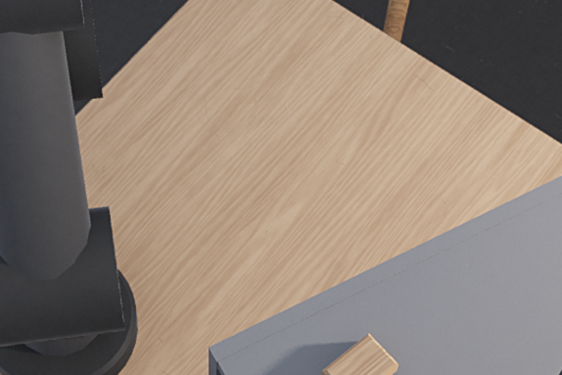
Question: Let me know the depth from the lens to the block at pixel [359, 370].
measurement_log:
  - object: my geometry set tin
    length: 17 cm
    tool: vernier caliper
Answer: approx. 57.9 cm

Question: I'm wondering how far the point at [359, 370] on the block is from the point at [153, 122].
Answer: approx. 72.7 cm

